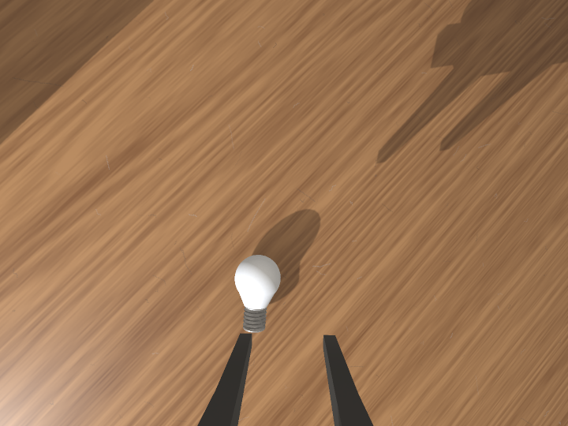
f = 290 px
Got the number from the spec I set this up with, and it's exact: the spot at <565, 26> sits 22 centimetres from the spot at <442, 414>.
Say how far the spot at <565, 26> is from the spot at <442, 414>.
22 centimetres
